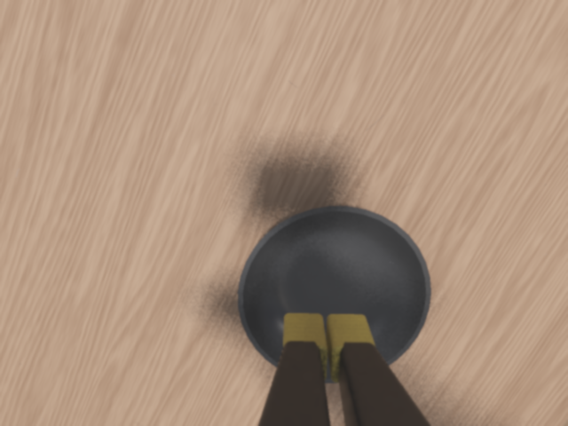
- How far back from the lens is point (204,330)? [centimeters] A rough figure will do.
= 25
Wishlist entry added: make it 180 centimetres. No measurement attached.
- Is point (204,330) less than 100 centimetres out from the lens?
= Yes
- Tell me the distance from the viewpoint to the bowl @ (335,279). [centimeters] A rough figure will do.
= 24
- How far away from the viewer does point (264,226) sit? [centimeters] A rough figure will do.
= 23
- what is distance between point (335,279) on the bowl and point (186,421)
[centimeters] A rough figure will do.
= 15
